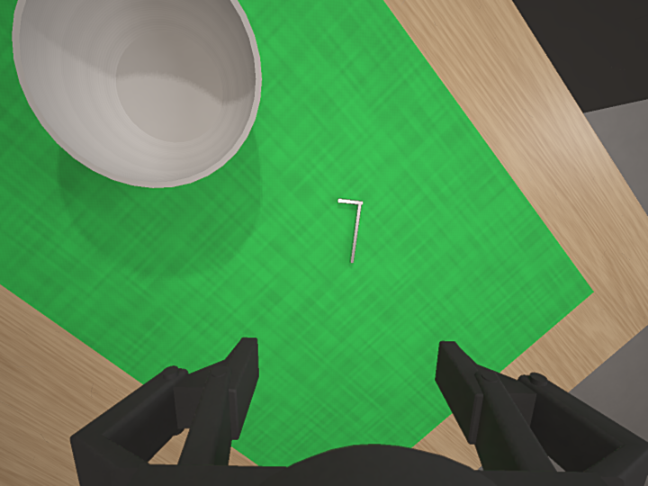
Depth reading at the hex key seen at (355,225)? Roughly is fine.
0.21 m

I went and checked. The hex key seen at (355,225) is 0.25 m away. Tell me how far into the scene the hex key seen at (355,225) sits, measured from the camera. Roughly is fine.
0.25 m

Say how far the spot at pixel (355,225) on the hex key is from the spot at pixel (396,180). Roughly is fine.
0.05 m

